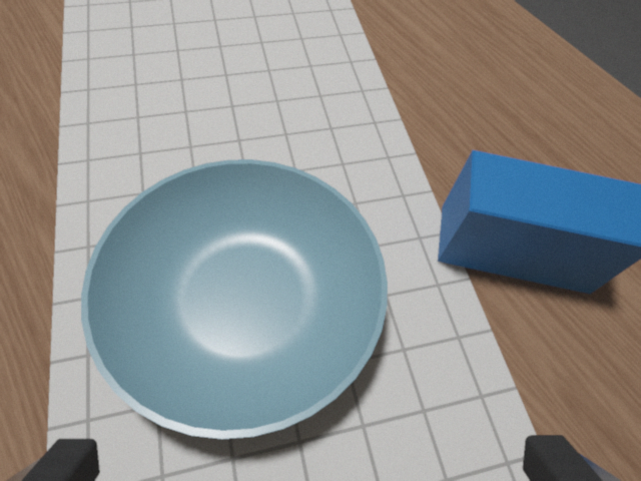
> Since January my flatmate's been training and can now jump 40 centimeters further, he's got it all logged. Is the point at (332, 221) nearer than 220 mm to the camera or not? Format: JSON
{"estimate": false}
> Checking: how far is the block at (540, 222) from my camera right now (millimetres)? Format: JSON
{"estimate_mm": 227}
